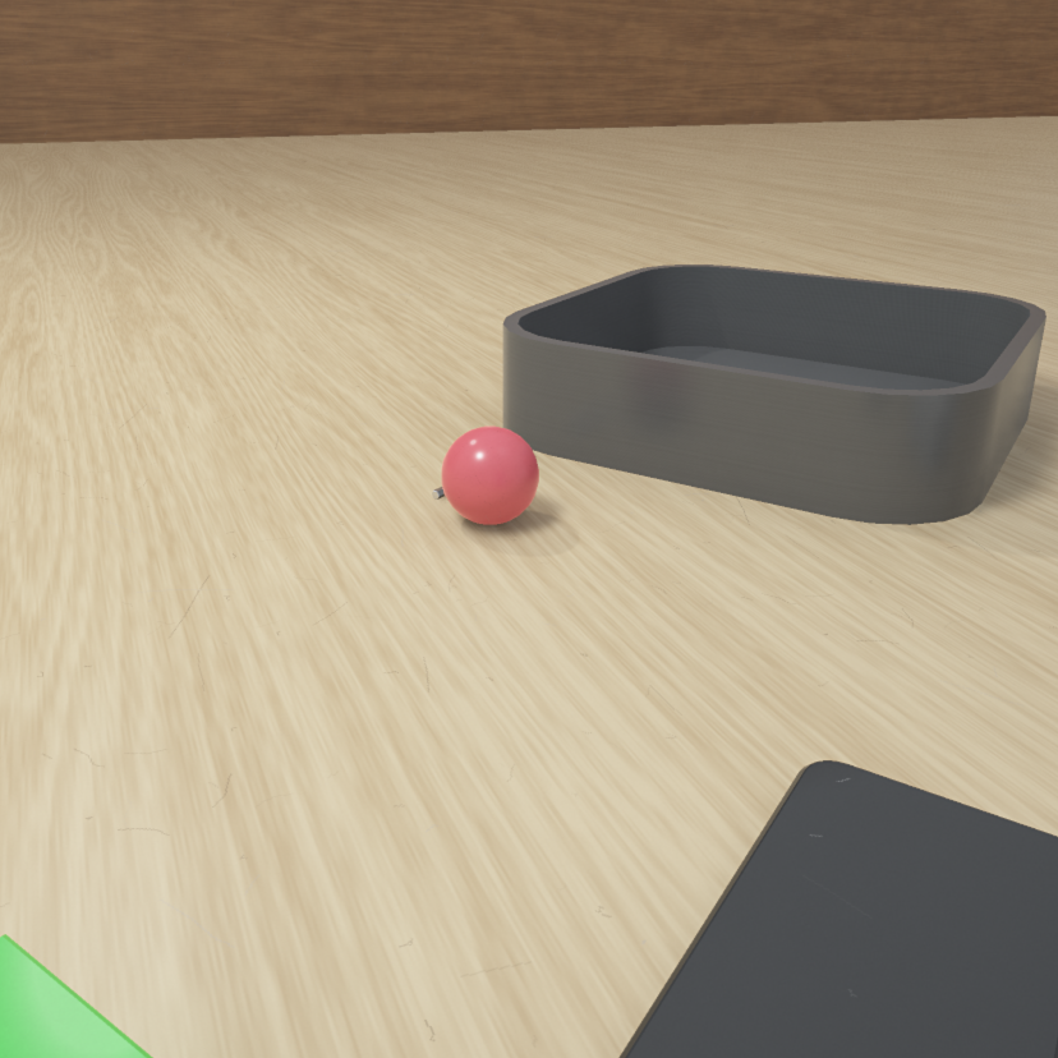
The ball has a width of 3.8 cm.
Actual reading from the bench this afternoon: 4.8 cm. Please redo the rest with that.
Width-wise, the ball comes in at 4.8 cm.
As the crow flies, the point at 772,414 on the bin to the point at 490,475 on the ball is 15.5 cm.
